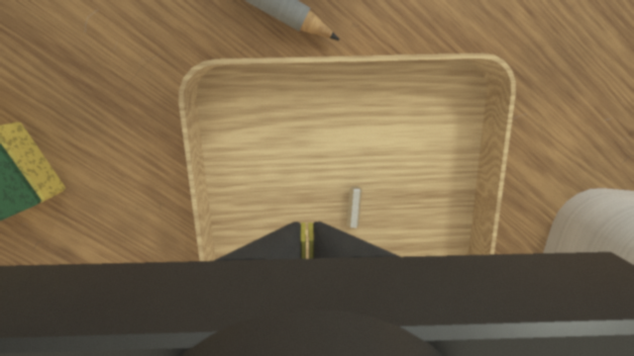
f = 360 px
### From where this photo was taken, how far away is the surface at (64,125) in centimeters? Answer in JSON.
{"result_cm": 25.6}

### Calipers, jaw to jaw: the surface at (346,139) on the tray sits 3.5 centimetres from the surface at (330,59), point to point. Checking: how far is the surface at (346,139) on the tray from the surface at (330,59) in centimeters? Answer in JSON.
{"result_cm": 3.5}

